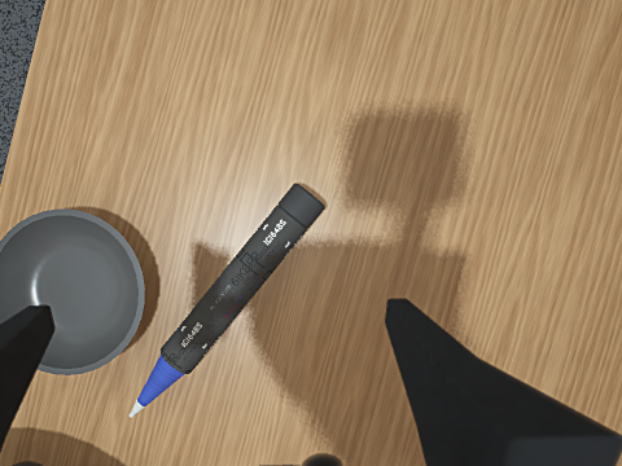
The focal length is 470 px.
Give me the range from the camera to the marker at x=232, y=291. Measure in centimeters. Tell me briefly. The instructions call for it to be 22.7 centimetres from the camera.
Relative to the camera, the marker at x=232, y=291 sits at a depth of 21.3 centimetres.

